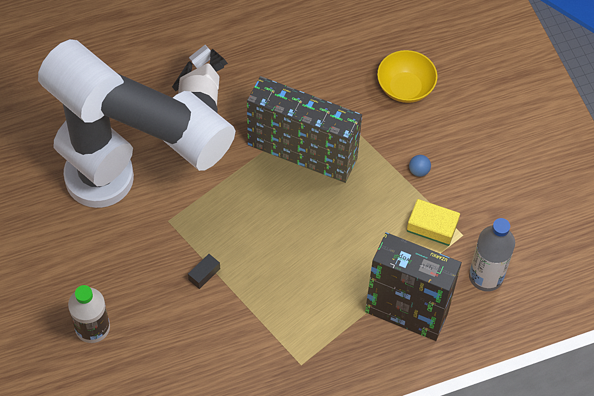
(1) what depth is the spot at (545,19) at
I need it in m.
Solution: Roughly 3.87 metres.
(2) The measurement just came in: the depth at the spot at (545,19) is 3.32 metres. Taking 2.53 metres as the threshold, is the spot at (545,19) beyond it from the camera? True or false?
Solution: True
